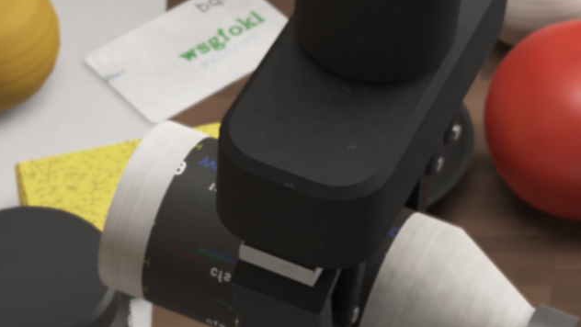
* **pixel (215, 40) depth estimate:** 98.3 cm
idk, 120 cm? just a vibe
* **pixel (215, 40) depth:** 98.3 cm
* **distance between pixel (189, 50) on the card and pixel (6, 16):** 9.8 cm
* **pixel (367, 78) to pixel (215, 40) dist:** 39.8 cm
